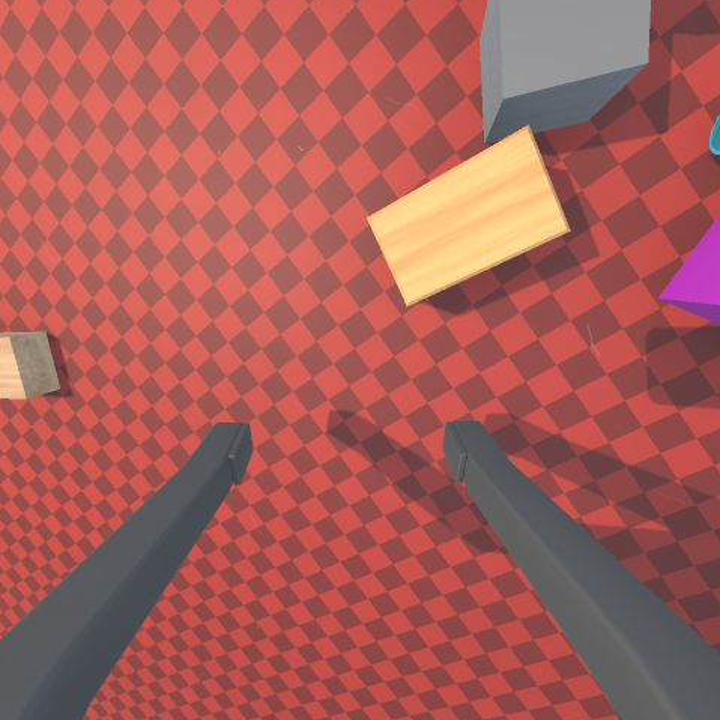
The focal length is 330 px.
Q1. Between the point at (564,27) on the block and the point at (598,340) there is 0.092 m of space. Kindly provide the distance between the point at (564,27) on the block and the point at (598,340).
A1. 0.092 m.

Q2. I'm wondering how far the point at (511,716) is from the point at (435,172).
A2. Around 0.255 m.

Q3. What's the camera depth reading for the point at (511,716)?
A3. Around 0.173 m.

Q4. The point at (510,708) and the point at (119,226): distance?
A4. Around 0.3 m.

